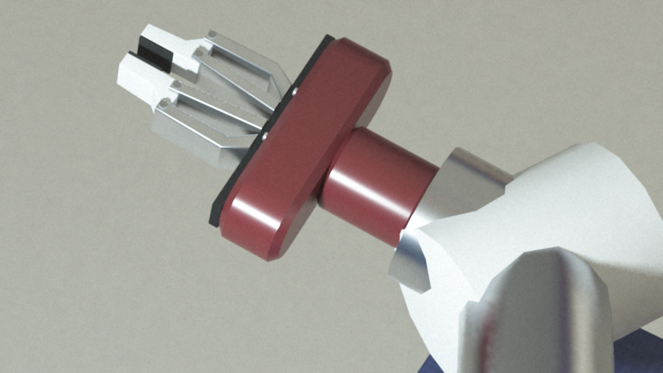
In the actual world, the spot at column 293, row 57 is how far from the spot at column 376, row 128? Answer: The segment joining the spot at column 293, row 57 and the spot at column 376, row 128 has a length of 0.12 m.
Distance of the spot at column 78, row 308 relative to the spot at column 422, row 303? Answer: A straight line from the spot at column 422, row 303 to the spot at column 78, row 308 would be 1.13 m long.
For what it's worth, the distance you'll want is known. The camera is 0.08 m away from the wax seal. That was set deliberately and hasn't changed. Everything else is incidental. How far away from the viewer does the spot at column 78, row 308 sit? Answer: In camera coordinates, the spot at column 78, row 308 has a depth of 2.64 m.
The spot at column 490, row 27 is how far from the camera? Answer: Seen from the camera, the spot at column 490, row 27 lies at a depth of 2.86 m.
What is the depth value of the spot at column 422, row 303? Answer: The depth of the spot at column 422, row 303 is 1.55 m.
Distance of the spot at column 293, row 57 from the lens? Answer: The scene depth at the spot at column 293, row 57 is 2.83 m.
